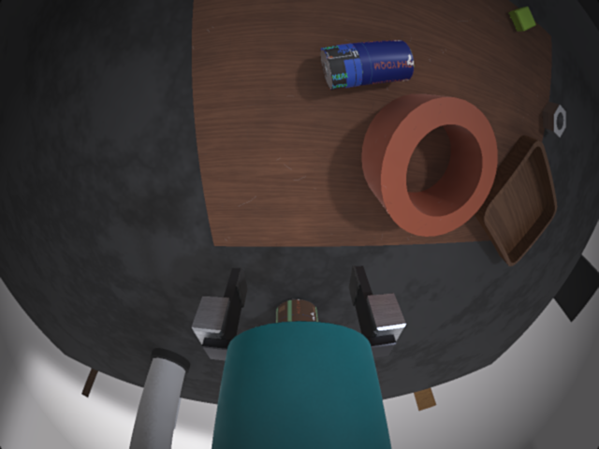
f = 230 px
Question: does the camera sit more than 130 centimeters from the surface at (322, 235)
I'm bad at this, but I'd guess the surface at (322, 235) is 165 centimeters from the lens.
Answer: No.

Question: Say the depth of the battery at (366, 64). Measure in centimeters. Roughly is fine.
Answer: 12 centimeters.

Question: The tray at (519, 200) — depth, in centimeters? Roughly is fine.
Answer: 21 centimeters.

